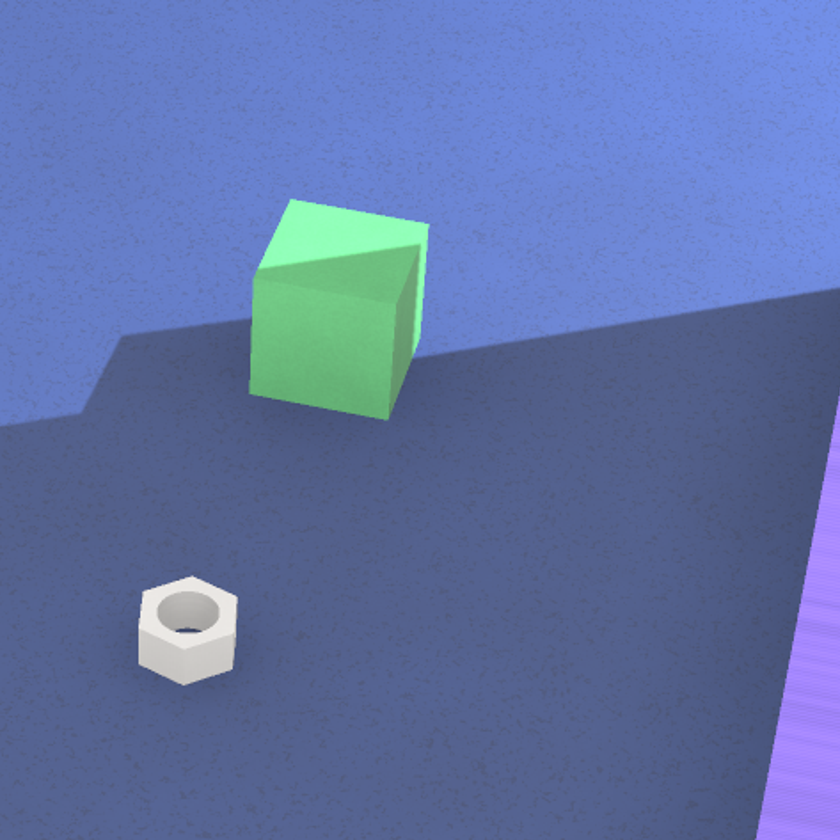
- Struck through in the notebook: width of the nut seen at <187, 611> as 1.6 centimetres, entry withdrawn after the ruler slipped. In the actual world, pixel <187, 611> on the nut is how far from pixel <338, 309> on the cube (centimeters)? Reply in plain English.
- My estimate is 8.4 centimetres.
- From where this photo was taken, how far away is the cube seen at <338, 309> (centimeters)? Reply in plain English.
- The cube seen at <338, 309> sits about 66 centimetres away.
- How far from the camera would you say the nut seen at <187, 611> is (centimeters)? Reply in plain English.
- Depth: 61.4 centimetres.
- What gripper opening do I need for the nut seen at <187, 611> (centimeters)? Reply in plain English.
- Looks like 1.9 centimetres.
